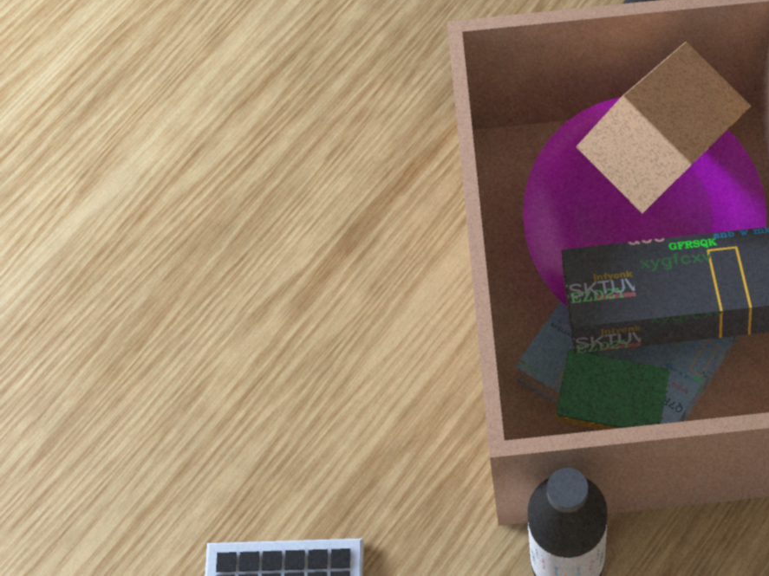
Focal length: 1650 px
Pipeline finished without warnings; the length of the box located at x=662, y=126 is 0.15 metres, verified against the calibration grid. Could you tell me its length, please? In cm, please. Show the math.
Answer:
Actual size = 15.0 cm (from the question)
No estimate is needed, so the answer is 15.0 cm.
